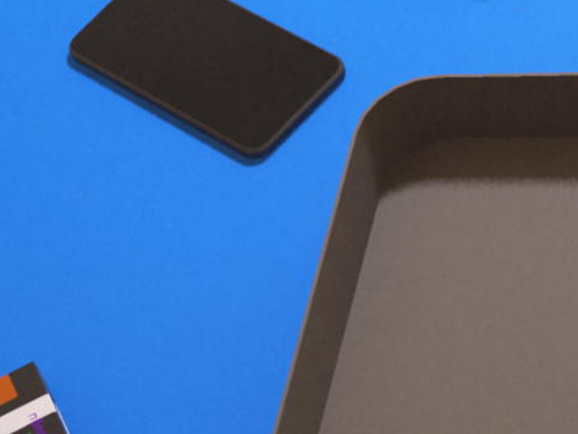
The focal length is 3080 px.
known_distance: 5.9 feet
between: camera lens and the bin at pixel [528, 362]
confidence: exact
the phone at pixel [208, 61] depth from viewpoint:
6.6 feet.
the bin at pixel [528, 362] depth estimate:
5.9 feet.
